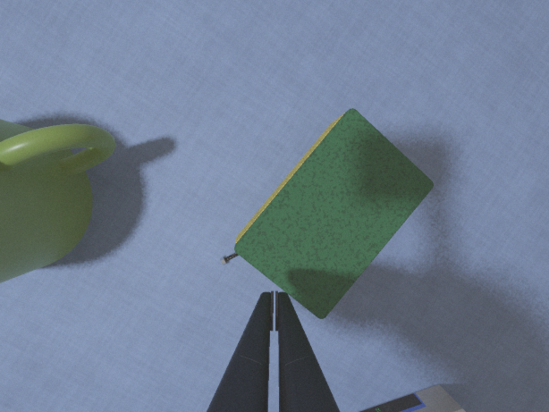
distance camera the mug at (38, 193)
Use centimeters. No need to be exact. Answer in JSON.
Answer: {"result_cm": 13}
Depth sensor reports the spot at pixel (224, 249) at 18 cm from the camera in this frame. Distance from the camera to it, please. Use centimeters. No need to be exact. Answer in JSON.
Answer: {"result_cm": 18}
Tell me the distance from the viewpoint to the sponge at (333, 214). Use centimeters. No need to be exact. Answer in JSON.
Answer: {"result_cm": 15}
